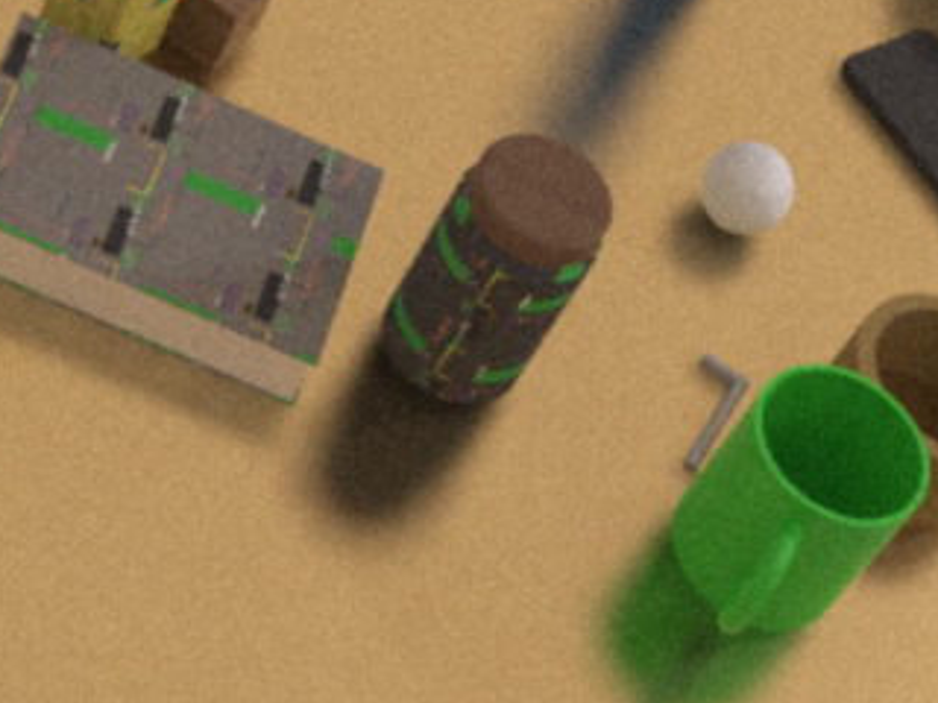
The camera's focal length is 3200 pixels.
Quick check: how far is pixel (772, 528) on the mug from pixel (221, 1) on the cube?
0.34 metres
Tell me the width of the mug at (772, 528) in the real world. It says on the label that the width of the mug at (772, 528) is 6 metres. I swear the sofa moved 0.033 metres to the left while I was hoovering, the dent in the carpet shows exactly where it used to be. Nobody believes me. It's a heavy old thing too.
That 6 metres doesn't fit this picture. I'd estimate 0.08 metres.
